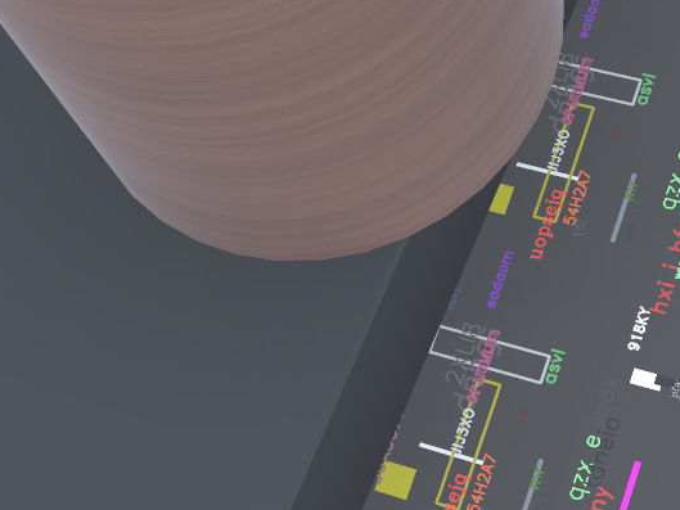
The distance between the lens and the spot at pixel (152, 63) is 10.3 inches.
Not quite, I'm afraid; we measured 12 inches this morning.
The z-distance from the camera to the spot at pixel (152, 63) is 12 inches.
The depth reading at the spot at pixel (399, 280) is 15 inches.
